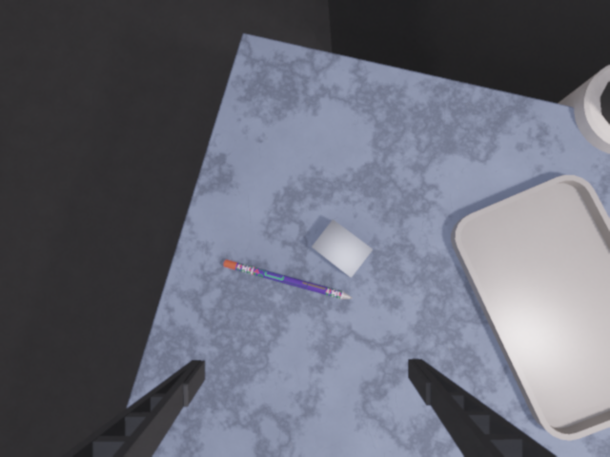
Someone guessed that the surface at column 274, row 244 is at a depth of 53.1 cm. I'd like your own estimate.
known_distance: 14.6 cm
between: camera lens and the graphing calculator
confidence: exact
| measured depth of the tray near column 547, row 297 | 38.6 cm. |
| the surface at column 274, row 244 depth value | 42.2 cm. |
